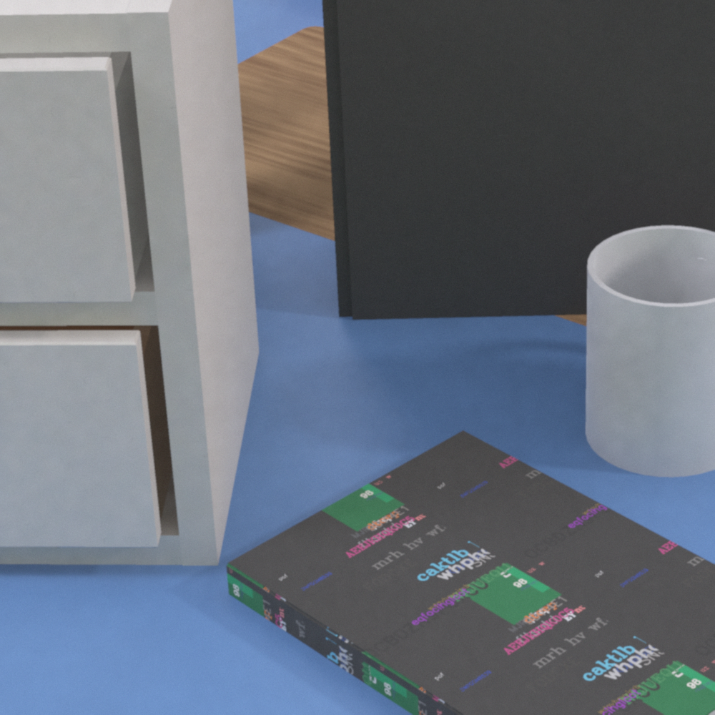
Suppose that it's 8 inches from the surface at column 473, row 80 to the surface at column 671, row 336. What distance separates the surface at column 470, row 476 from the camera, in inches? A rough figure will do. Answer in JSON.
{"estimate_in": 47}
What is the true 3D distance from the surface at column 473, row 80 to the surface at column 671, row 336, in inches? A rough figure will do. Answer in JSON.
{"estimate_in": 8}
